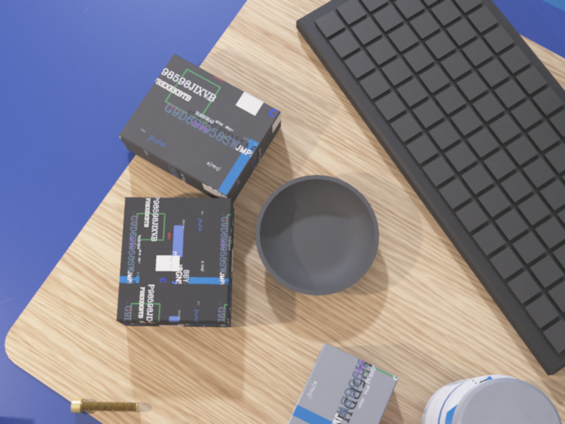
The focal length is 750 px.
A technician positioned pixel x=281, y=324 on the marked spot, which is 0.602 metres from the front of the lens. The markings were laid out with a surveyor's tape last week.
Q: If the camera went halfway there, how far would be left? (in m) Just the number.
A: 0.301
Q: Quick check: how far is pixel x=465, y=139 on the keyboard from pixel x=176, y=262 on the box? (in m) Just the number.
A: 0.259
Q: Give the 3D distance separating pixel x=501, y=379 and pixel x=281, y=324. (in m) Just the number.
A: 0.189
